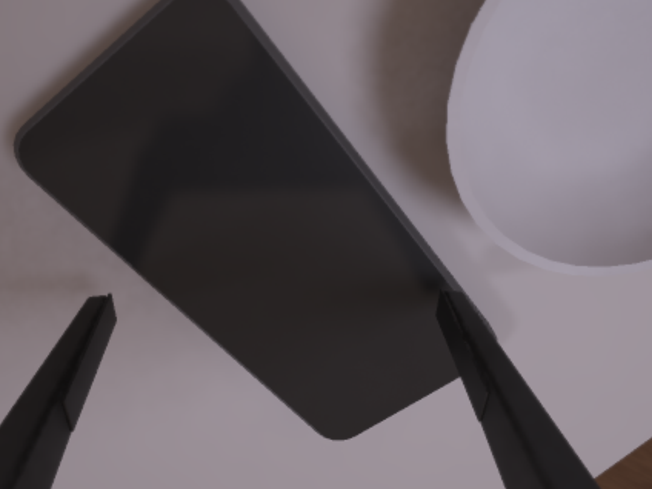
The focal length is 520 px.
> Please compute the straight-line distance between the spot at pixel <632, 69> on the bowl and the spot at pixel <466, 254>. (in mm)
I get 70 mm.
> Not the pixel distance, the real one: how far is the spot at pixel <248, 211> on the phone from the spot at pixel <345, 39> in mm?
approx 54 mm
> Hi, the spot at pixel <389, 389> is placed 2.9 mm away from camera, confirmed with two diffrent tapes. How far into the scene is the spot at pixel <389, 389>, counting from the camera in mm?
It looks closer to 188 mm, so I'd double-check that 2.9 mm.
